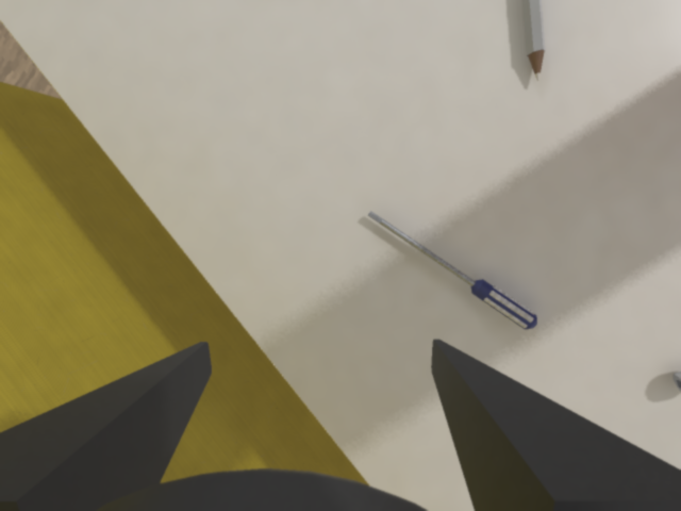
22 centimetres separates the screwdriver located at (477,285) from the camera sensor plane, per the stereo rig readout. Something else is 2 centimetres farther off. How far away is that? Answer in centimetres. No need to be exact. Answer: 24 centimetres
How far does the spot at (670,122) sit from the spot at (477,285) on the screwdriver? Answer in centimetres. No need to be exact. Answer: approx. 14 centimetres
